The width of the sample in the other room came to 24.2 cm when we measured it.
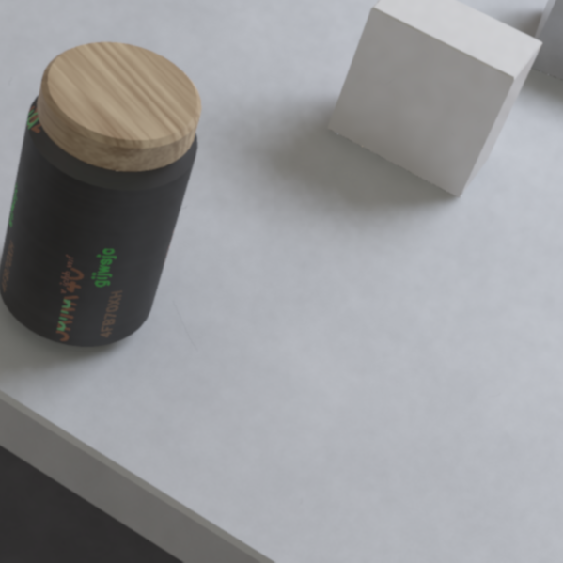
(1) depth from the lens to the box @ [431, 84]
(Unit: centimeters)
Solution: 68.6 cm.
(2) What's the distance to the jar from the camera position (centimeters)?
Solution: 53.7 cm.
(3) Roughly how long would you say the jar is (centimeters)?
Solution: 12.1 cm.
